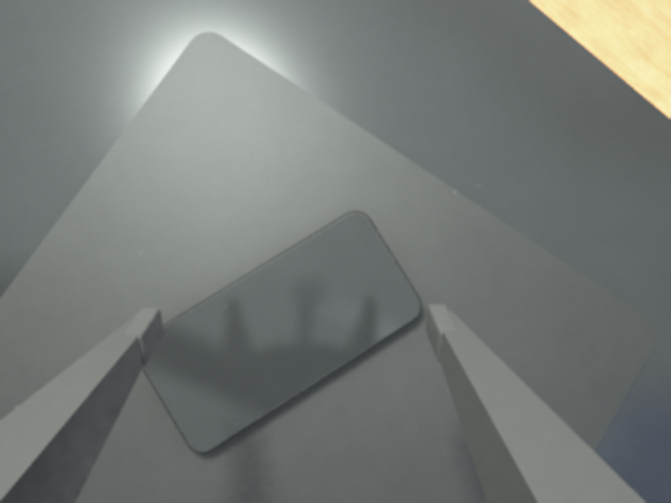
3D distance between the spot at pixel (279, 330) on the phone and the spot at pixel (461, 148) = 0.14 meters.
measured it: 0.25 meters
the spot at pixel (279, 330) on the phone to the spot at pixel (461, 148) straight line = 0.25 meters.
